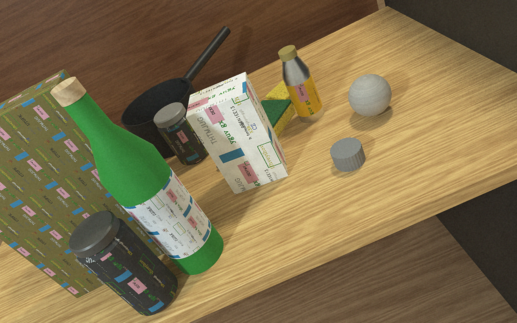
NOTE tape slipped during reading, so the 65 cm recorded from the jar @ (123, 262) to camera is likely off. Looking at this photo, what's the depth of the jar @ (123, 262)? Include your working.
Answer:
Physical size: about 15.7 cm
Edges: (81, 221), (166, 306)
Apparent size = sqrt((166 - 81)^2 + (306 - 221)^2) = 120 px
Focal length: about 390 px
Depth = focal length * physical size / apparent size = 390 * 15.7 / 120 = 51.0 cm
